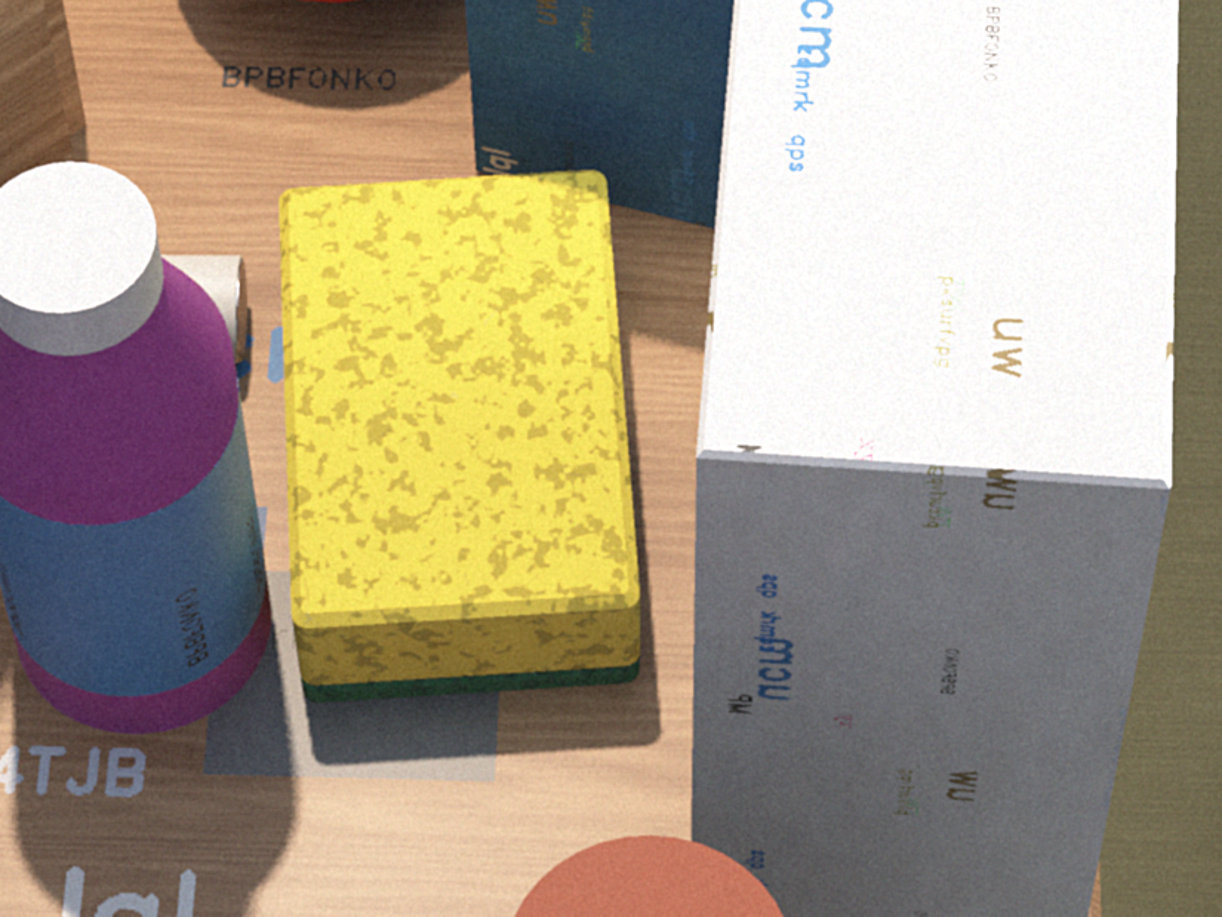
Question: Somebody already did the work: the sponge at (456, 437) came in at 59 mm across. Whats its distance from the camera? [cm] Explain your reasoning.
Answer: Actual span ≈ 5.9 cm (as stated)
Edges: (287, 446), (625, 426)
Span in pixels = √((625 − 287)² + (446 − 426)²) = 339 px
Focal length ≈ 4320 px
Distance from the camera = focal length × actual span / span in pixels = 4320 × 5.9 / 339 = 75.2 cm
